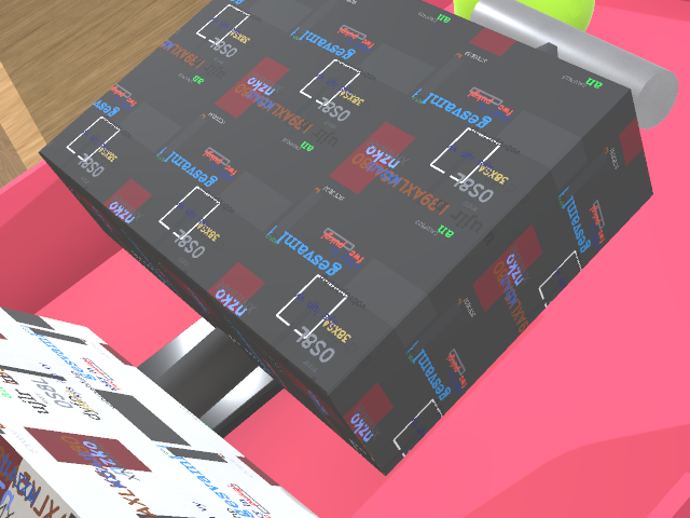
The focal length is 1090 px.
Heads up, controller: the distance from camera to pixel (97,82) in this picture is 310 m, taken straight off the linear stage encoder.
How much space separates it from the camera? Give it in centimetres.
Roughly 311.2 centimetres. The 310 m figure must have the wrong number or unit.
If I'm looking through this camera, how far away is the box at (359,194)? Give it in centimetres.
about 41 centimetres
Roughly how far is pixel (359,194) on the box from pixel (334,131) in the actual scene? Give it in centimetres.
about 3.9 centimetres
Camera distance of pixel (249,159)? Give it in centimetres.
about 44.4 centimetres
